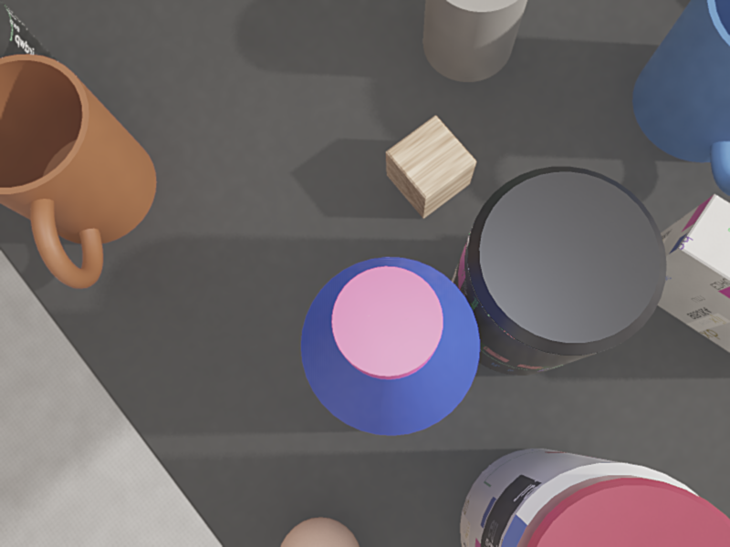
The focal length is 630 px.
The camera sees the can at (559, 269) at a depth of 23.4 cm.
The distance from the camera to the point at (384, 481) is 32.5 cm.
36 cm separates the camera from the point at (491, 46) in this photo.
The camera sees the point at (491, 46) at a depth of 36 cm.
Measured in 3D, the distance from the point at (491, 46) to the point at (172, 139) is 20.1 cm.
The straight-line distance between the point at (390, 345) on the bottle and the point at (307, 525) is 17.2 cm.
